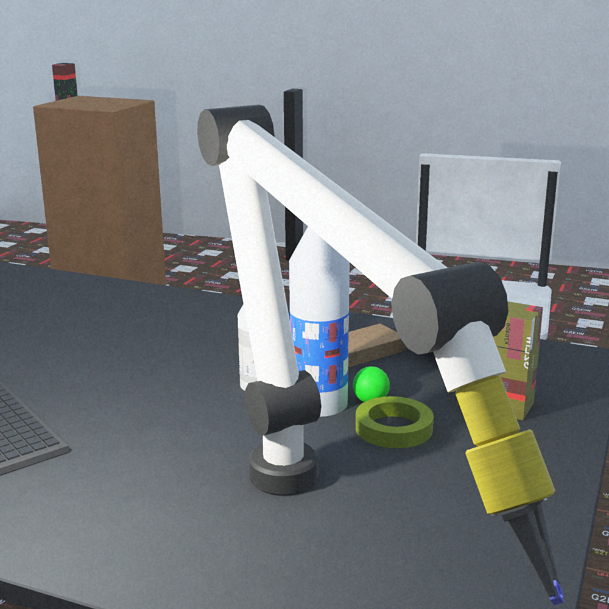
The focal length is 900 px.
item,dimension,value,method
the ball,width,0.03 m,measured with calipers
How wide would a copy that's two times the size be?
It works out to 0.06 m.

